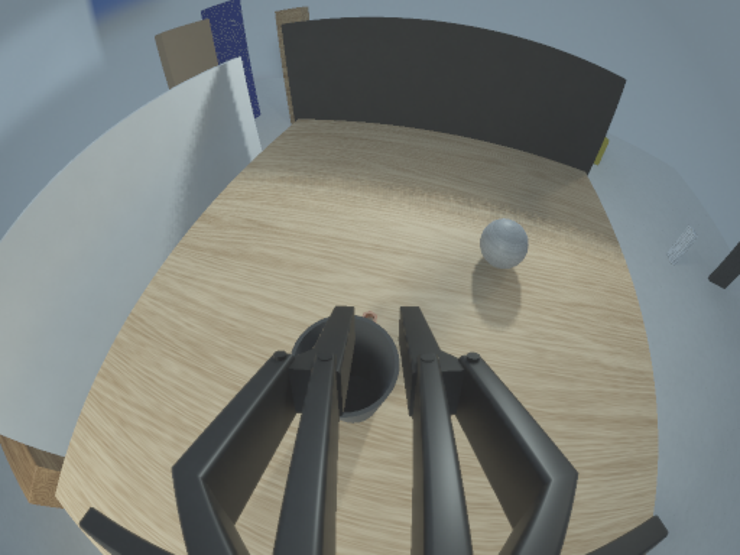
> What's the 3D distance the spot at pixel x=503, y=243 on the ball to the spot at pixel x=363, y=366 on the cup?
8.5 inches
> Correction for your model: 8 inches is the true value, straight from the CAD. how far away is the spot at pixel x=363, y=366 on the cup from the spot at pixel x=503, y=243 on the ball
8 inches
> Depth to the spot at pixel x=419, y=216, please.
15.9 inches
